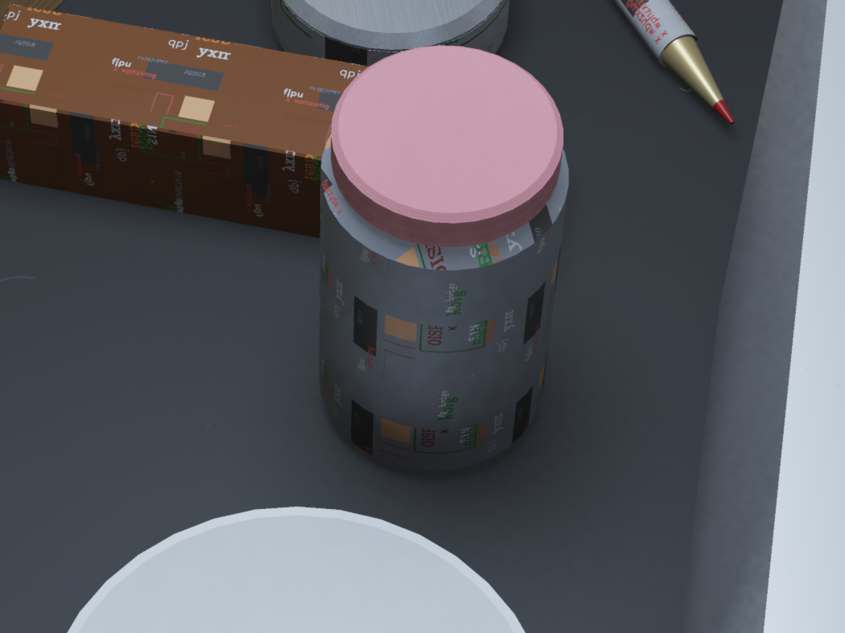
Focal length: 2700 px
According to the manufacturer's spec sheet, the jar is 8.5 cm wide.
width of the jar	8.5 cm.
